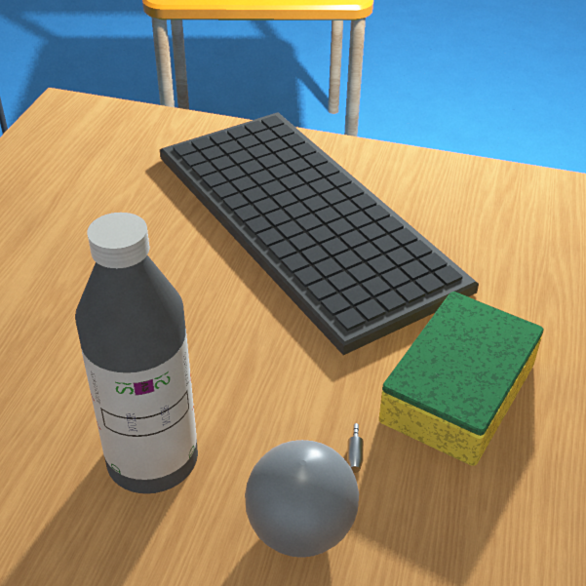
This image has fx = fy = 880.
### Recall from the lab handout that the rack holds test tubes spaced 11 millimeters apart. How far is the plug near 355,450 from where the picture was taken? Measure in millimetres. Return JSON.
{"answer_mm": 572}

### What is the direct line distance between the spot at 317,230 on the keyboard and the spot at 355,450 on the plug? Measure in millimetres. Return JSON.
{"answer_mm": 223}

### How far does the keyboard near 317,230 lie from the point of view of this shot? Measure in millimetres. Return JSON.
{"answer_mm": 732}

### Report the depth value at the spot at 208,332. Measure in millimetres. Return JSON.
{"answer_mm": 667}

